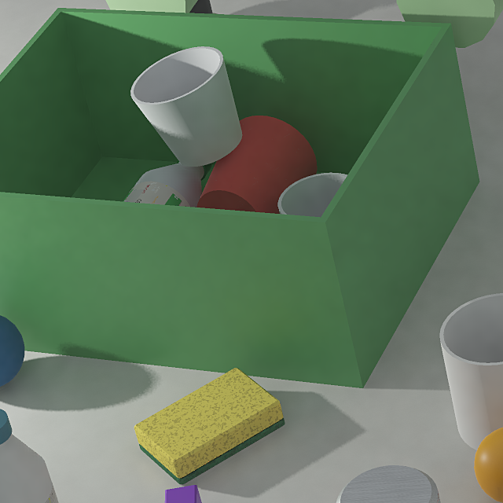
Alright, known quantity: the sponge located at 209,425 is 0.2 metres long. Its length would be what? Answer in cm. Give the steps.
Real size = 20.0 cm (from the question)
So the length is 20.0 cm.
